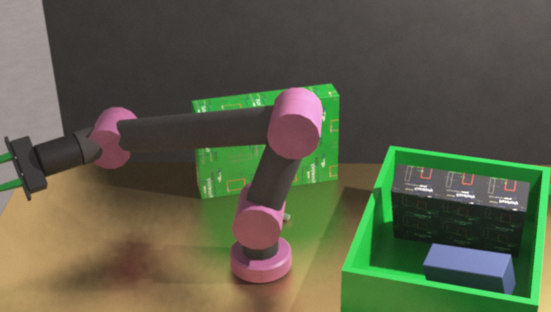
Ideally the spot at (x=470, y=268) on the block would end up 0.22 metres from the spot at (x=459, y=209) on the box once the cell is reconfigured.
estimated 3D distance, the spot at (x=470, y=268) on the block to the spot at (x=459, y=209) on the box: 0.16 metres.
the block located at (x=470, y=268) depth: 1.38 metres.
